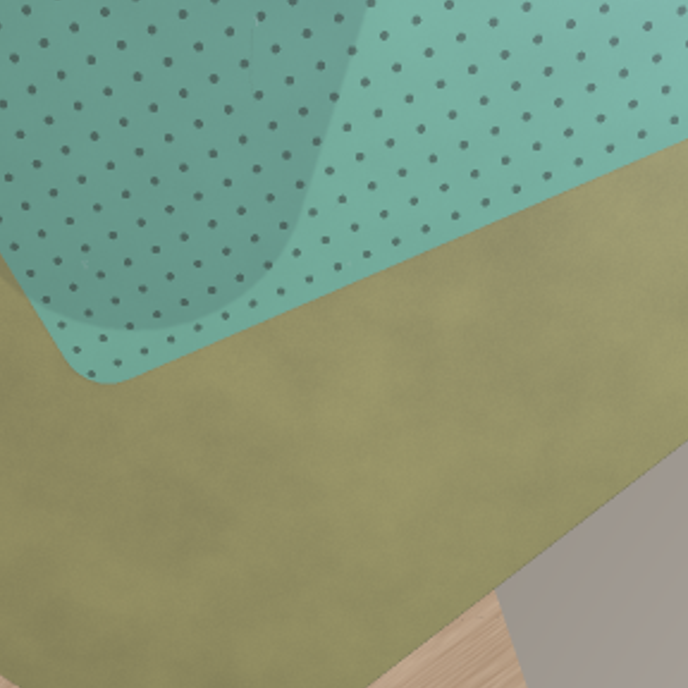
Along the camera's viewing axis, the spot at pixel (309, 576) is 33.6 cm out.
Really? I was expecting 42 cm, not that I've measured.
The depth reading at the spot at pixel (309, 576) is 33.6 cm.
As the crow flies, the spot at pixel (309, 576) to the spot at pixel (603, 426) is 10.1 cm.
